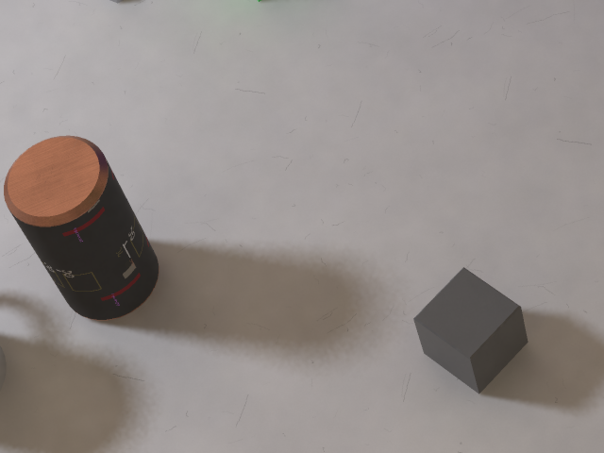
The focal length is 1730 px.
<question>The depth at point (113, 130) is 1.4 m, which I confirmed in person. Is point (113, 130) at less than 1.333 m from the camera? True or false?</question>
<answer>false</answer>
